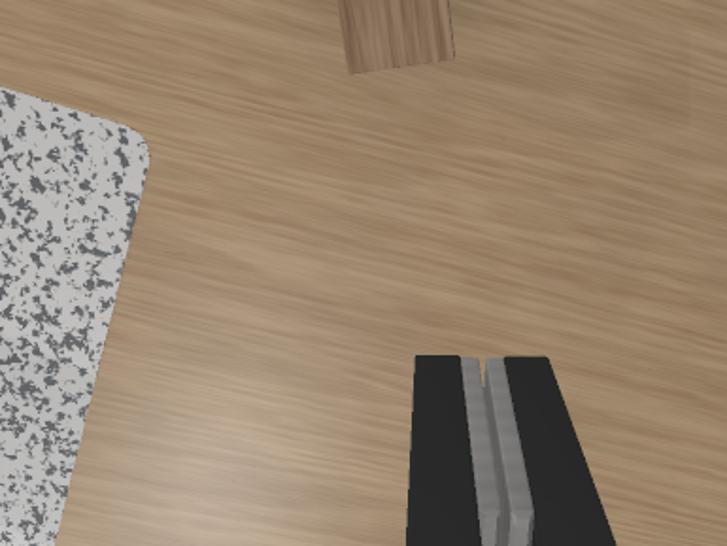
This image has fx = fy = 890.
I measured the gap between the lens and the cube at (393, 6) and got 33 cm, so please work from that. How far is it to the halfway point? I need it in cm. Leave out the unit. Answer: 16.5
